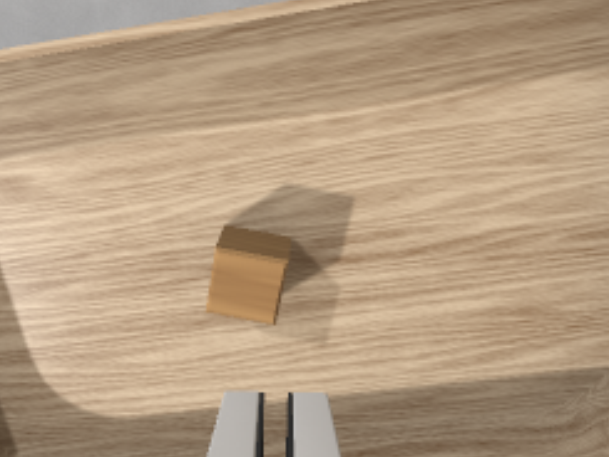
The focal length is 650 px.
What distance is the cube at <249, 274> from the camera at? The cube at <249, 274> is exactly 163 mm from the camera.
163 mm
